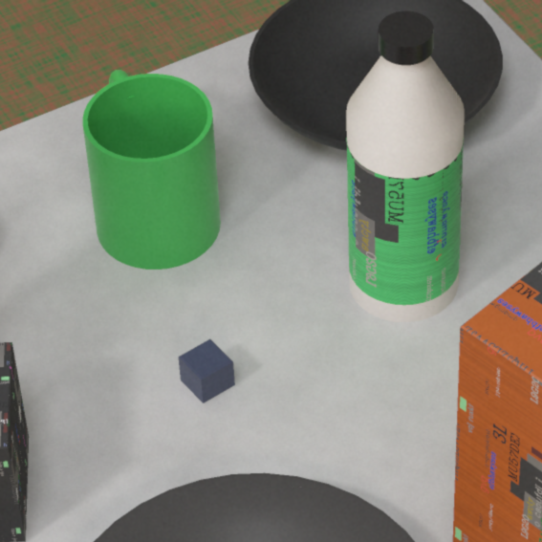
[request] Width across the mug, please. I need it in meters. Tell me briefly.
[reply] Roughly 0.07 m.
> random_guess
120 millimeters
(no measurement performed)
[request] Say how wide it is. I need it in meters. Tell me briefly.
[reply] 0.07 m, roughly.
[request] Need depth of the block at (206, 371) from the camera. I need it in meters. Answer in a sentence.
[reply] The block at (206, 371) sits about 1.35 m away.
